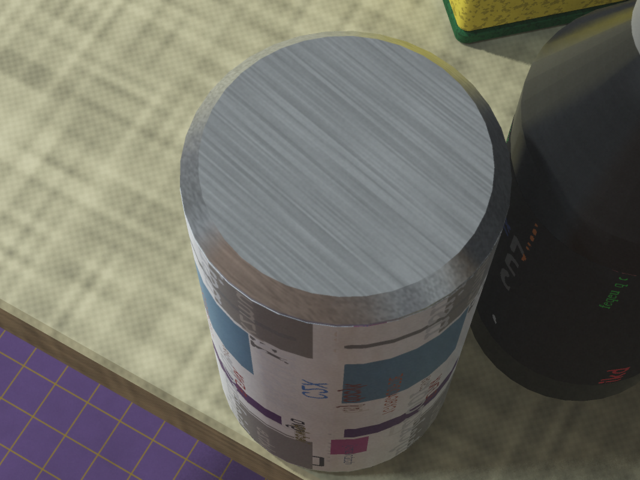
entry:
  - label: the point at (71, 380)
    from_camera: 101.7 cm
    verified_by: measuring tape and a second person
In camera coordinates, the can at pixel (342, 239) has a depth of 22.7 cm.
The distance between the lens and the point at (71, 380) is 101.7 cm.
